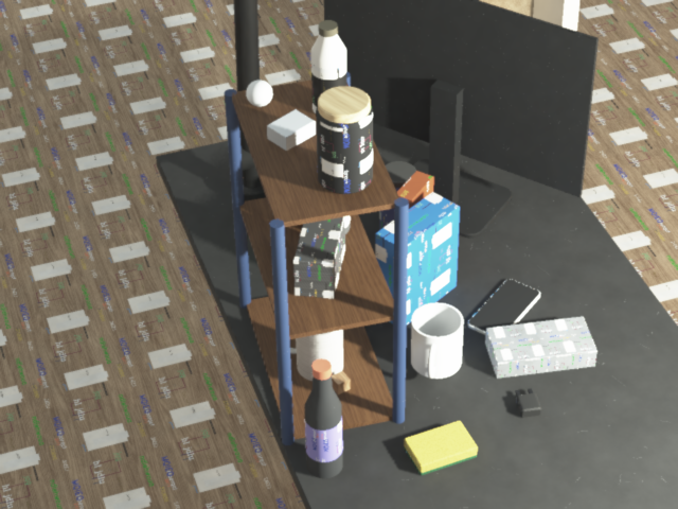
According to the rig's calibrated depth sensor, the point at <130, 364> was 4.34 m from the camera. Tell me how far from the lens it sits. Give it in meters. 4.34
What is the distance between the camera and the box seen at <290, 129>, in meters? 2.78
